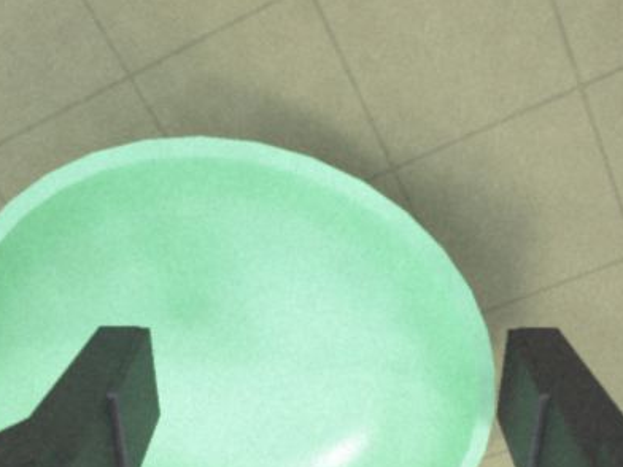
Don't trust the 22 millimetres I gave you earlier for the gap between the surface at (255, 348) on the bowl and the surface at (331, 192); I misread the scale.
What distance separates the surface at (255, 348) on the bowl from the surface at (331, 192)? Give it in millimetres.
Somewhere around 45 millimetres.
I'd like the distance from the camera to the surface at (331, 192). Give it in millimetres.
Depth: 106 millimetres.
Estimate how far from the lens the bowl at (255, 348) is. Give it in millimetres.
Depth: 134 millimetres.
